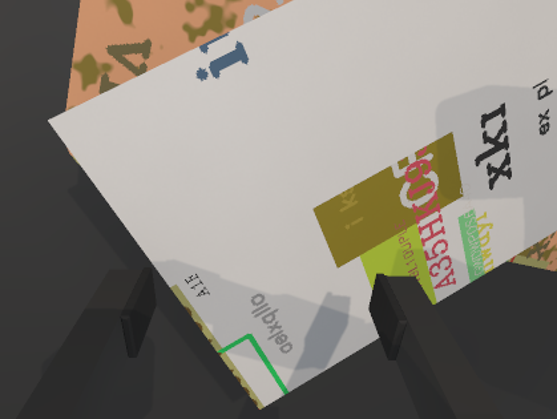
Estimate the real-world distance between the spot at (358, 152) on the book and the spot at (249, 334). Just about 6.8 centimetres.
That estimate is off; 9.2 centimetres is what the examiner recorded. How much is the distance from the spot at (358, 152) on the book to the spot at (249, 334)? Straight line: 9.2 centimetres.
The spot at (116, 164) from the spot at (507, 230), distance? I get 18.8 centimetres.
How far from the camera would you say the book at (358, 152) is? 14.7 centimetres.
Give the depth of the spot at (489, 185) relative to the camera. That's 17.5 centimetres.
